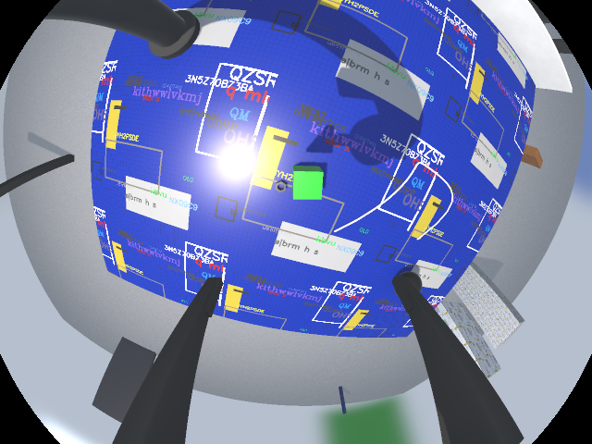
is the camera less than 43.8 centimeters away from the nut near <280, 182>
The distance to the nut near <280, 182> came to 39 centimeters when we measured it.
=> Yes
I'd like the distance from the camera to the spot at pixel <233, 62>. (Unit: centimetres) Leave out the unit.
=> 28.5
